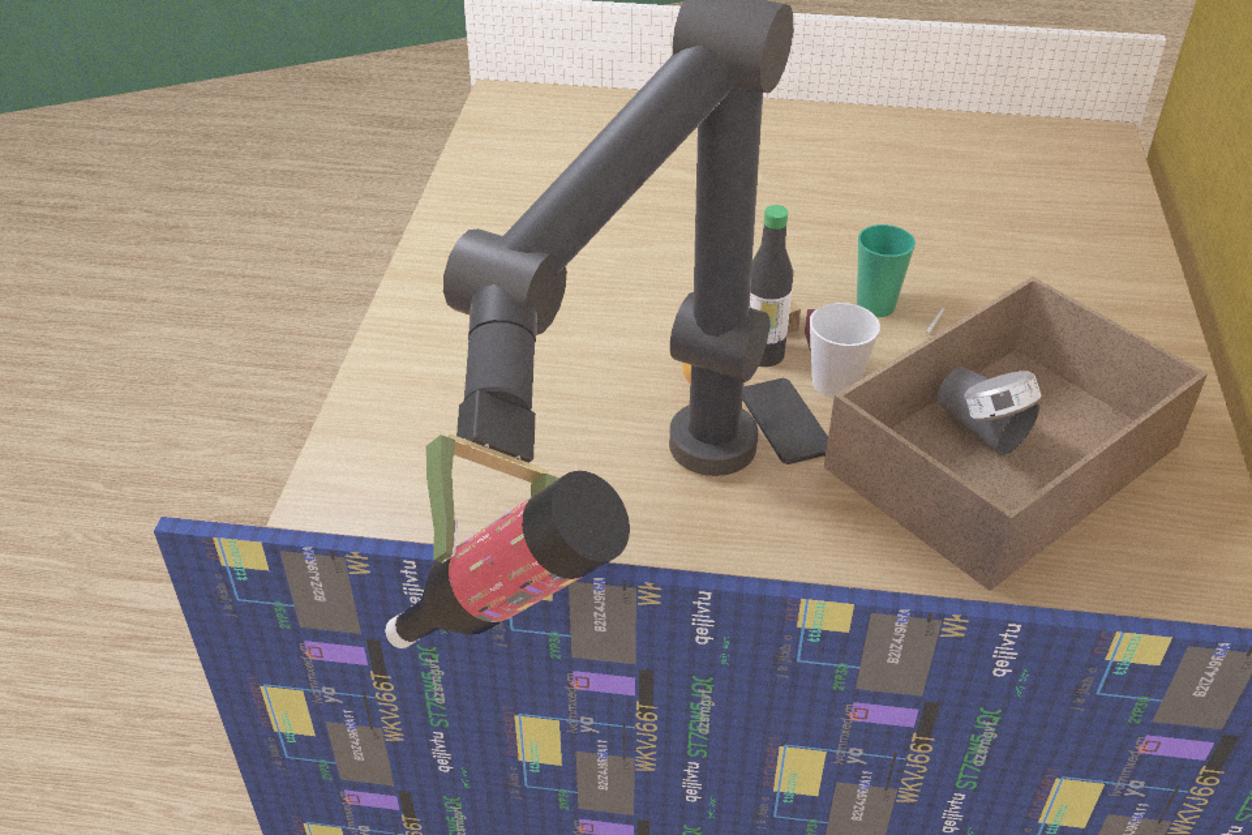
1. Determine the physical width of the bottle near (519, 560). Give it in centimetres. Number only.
7.3
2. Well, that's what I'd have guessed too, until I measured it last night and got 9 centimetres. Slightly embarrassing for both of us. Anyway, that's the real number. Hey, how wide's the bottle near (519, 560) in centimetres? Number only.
9
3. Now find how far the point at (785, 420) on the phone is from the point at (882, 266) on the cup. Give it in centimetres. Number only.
34.3
